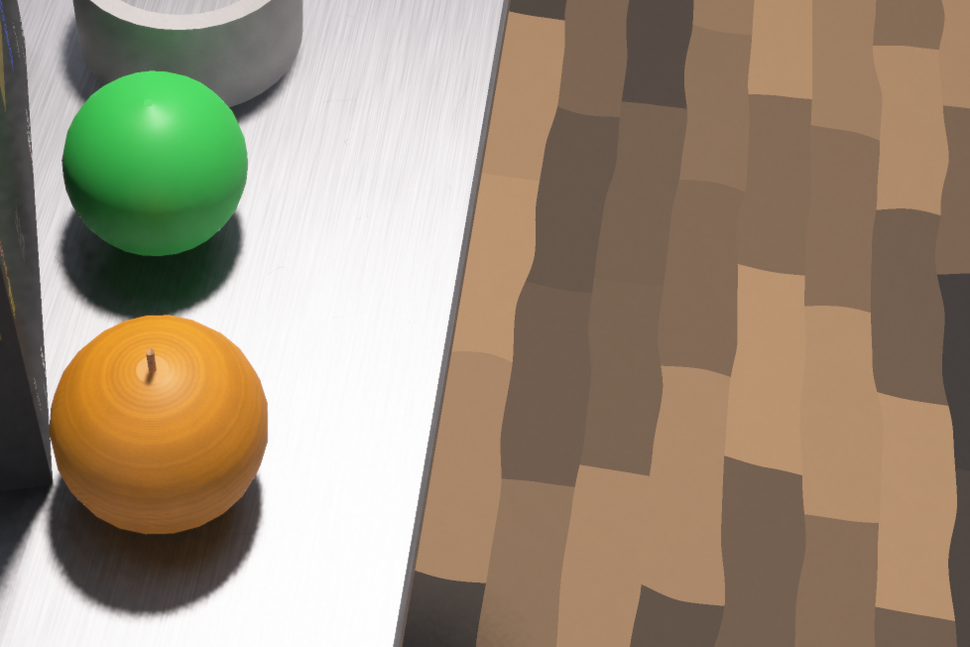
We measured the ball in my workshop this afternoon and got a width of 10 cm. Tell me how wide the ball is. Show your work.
Physical size = 10.0 cm (given)
No estimate is needed, so the answer is 10.0 cm.
